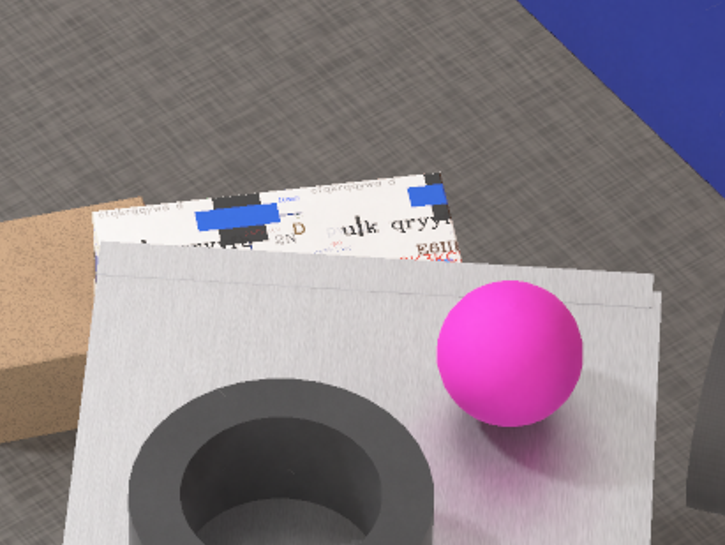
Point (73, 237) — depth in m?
2.77

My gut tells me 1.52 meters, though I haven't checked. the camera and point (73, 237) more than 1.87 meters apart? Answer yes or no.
yes

